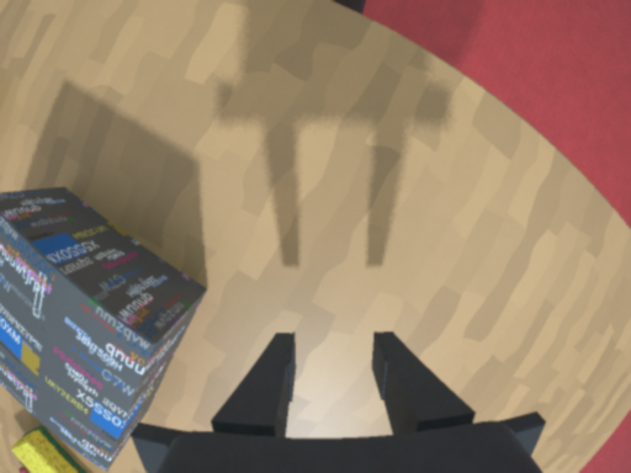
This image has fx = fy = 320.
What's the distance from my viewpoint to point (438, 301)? 0.149 metres
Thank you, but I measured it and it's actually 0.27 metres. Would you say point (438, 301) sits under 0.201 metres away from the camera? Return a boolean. false
